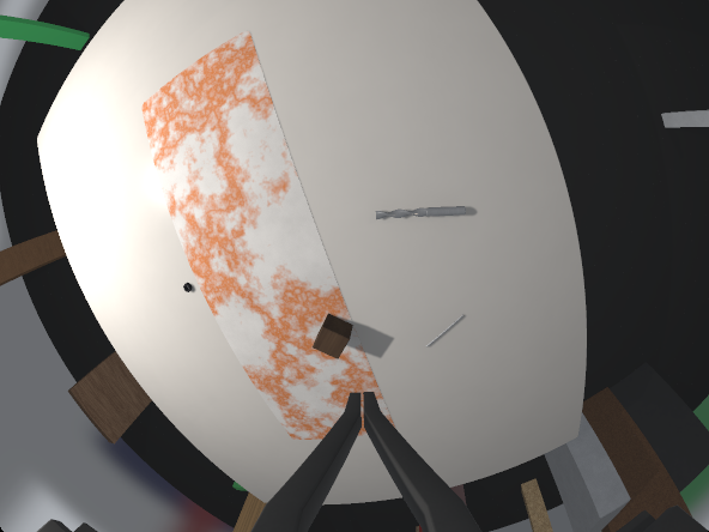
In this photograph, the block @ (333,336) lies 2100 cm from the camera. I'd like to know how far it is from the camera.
I think there's been a mix-up: it looks like 33.1 cm, not 2100 cm.
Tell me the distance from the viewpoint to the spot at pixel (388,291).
34.5 cm
